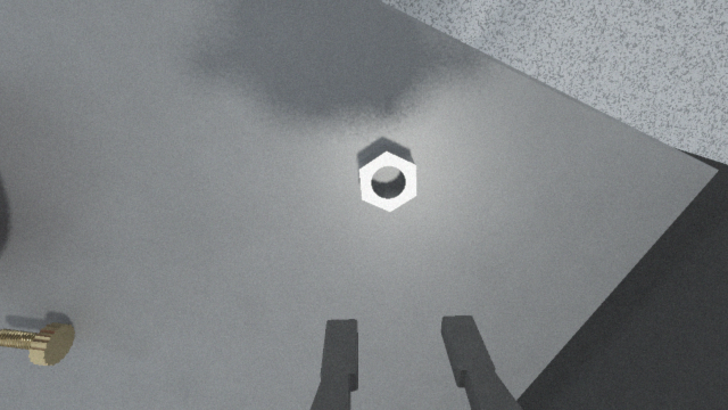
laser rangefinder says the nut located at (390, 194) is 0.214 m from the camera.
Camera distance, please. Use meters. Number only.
0.214

